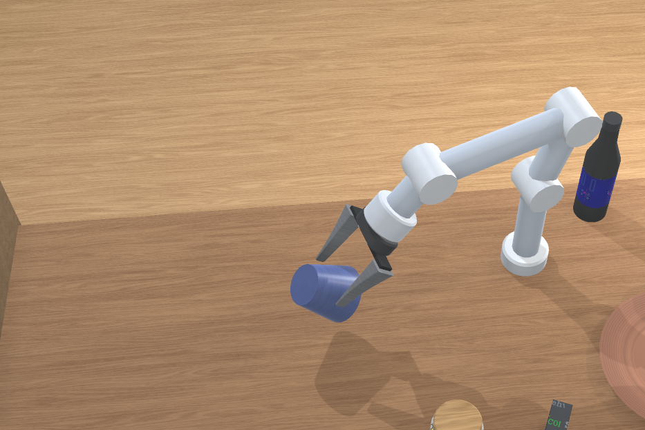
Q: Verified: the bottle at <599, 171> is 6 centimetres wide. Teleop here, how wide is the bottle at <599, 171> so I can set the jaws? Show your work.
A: True size = 6.0 cm (your figure)
Answer: 6.0 cm
